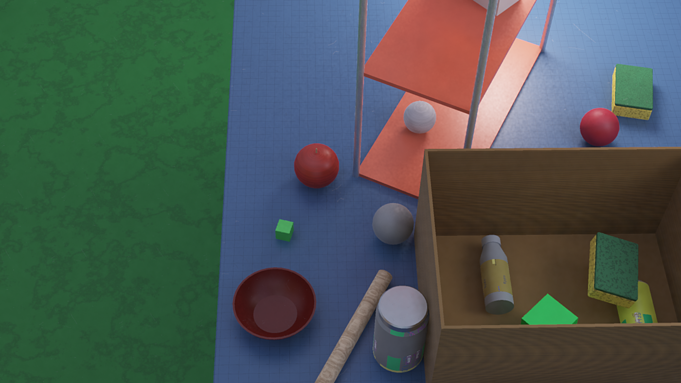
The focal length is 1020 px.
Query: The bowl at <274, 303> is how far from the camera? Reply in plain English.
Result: The scene depth at the bowl at <274, 303> is 1.58 m.
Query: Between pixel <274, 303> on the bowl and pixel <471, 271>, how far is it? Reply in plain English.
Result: Going straight from pixel <274, 303> on the bowl to pixel <471, 271> covers 0.32 m.
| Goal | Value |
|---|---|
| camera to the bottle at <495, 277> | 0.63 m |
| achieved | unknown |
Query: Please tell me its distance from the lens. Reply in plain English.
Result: The bottle at <495, 277> is at a depth of 1.56 m.
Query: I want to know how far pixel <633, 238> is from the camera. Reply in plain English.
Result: Pixel <633, 238> has a depth from the camera of 1.66 m.
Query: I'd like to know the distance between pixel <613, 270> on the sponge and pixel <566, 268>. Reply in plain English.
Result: A straight line from pixel <613, 270> on the sponge to pixel <566, 268> would be 0.12 m long.
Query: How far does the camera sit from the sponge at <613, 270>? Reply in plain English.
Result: The sponge at <613, 270> has a depth from the camera of 1.52 m.
